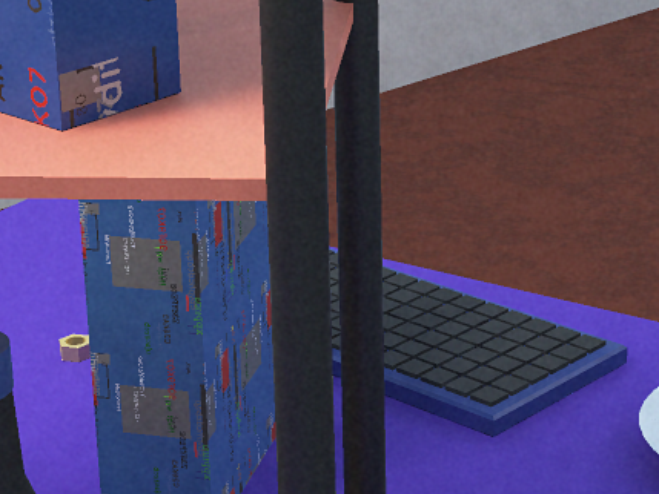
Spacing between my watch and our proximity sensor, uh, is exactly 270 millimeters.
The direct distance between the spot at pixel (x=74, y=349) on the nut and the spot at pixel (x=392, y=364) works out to 204 millimeters.
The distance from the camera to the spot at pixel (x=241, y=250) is 1059 millimeters.
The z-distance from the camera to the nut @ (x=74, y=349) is 1251 millimeters.
